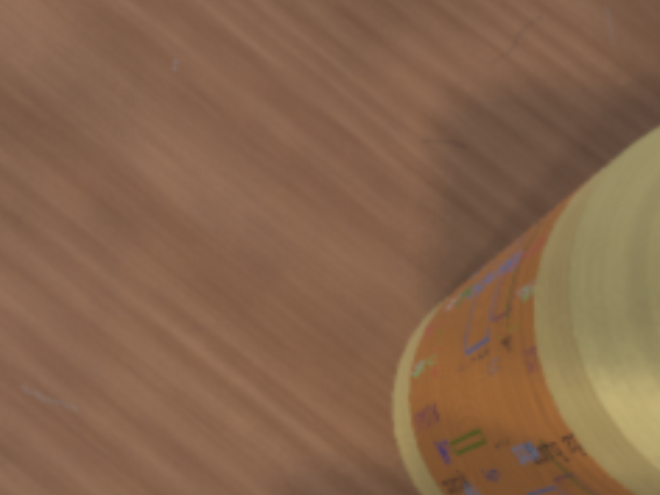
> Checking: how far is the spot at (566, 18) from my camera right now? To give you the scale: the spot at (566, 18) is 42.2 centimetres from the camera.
It's 42.2 centimetres away.
